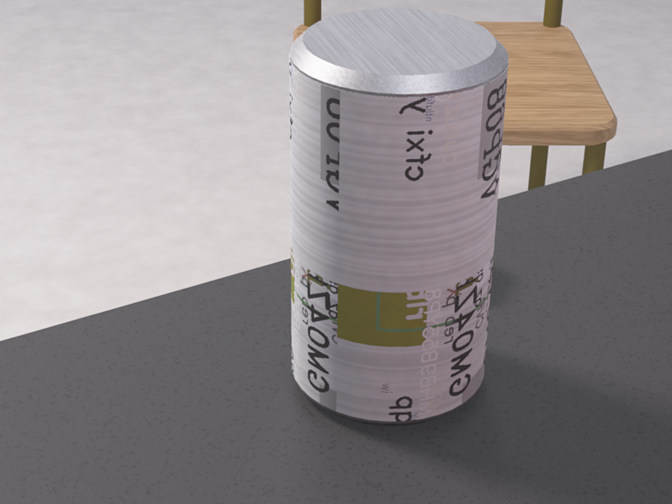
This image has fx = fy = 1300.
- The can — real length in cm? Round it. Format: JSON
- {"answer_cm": 13}
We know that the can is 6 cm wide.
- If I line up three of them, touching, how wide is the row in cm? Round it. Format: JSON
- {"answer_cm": 18}
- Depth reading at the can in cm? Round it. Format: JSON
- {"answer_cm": 36}
